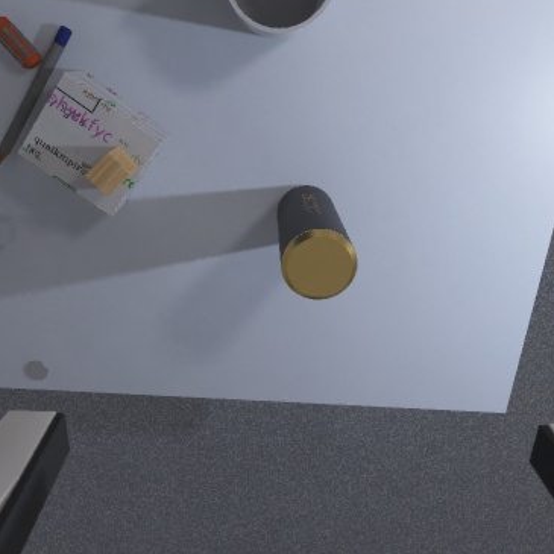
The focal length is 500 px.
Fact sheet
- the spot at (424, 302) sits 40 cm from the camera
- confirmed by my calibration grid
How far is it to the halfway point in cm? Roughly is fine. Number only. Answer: 20
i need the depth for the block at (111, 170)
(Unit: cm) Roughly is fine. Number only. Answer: 29
